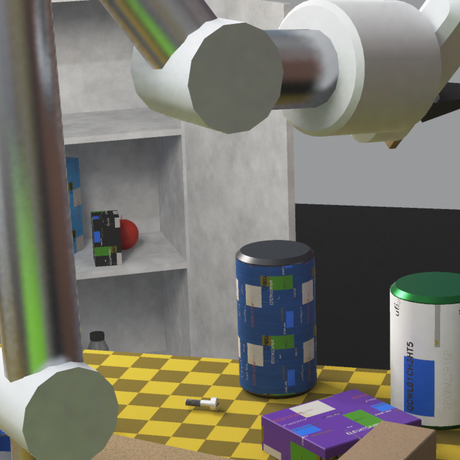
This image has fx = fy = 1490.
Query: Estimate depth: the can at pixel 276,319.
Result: roughly 1.23 m
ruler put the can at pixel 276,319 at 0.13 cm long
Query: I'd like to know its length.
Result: About 0.13 m, going by the photo. Is 0.13 cm a typo?
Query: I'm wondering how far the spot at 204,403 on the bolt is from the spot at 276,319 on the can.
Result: roughly 0.09 m
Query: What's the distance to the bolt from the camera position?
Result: roughly 1.23 m
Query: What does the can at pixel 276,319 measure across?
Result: roughly 0.06 m
